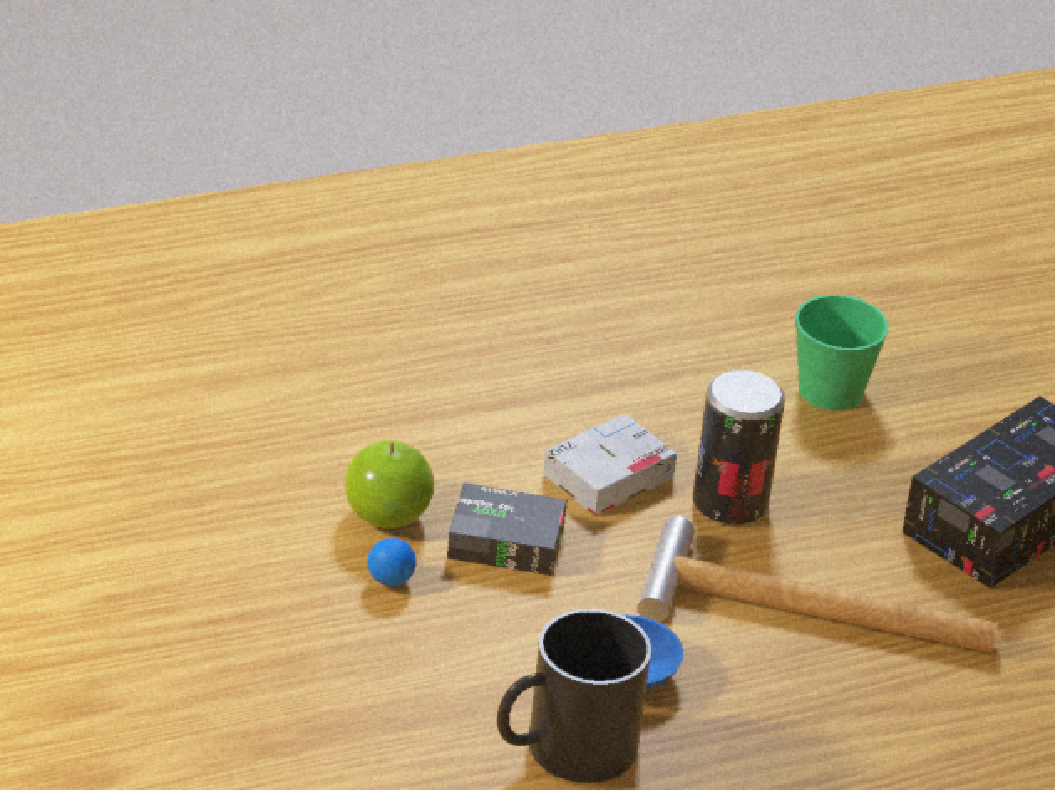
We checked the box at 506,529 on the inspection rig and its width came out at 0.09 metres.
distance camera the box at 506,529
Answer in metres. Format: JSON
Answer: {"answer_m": 3.01}
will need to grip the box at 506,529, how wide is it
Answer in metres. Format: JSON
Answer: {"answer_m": 0.09}
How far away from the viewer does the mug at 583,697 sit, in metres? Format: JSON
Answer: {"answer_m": 2.77}
